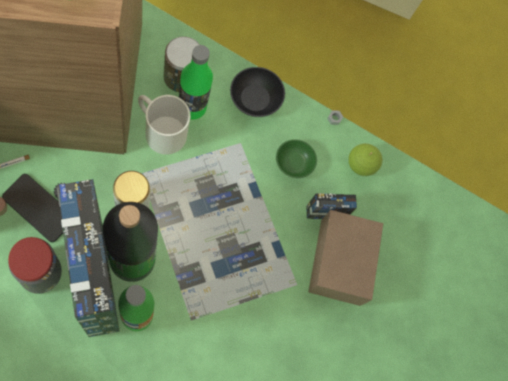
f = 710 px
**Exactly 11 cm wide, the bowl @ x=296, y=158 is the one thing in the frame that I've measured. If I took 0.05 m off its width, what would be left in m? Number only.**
0.06

